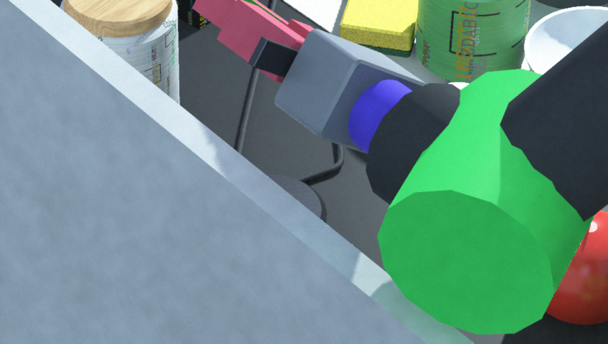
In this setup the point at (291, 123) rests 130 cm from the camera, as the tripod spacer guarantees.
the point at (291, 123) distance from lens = 130 cm
